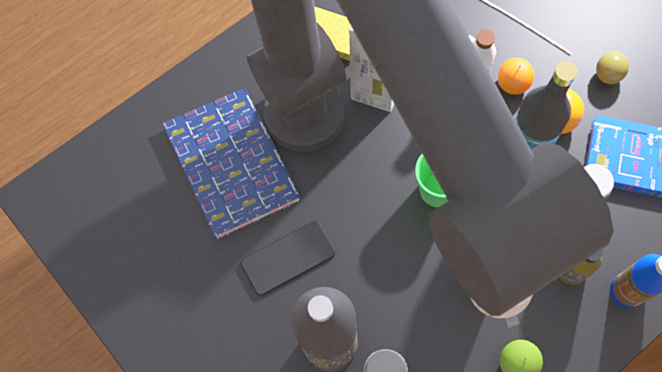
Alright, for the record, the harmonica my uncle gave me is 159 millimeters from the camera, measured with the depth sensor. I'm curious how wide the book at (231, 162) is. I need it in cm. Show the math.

Distance from the camera ≈ 128.4 cm
Edge pixels: (189, 181), (273, 143)
Size in pixels = √((273 - 189)² + (181 - 143)²) = 92 px
Focal length ≈ 740 px
Real size = distance from the camera × size in pixels / focal length = 128.4 × 92 / 740 = 16.0 cm
